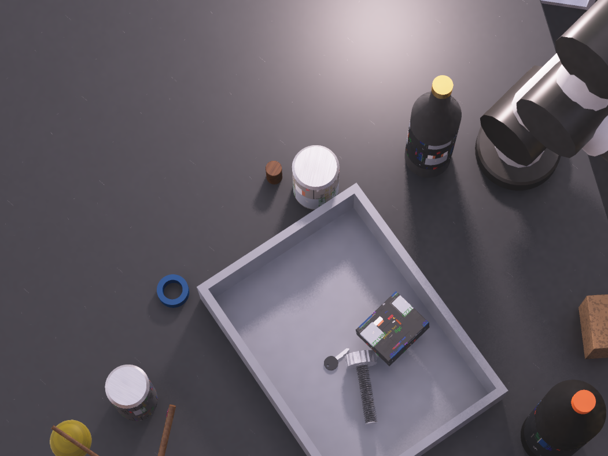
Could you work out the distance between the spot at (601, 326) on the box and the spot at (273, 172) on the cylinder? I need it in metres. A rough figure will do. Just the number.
0.6
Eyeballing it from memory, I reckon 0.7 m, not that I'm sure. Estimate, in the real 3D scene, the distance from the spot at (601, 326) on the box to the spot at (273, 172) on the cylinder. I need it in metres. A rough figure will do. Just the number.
0.6
